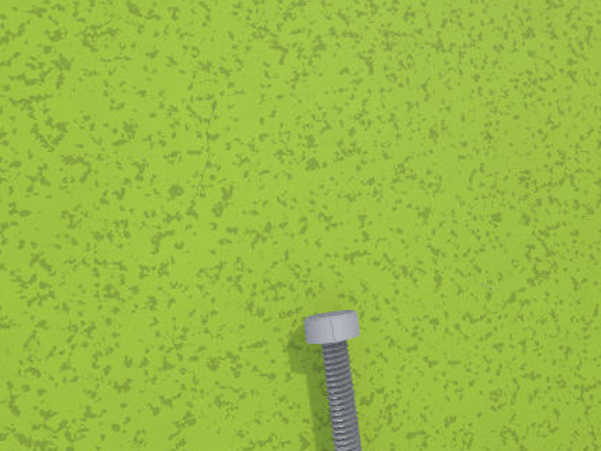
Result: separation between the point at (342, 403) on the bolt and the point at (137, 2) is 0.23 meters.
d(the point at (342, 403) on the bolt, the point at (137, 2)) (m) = 0.23
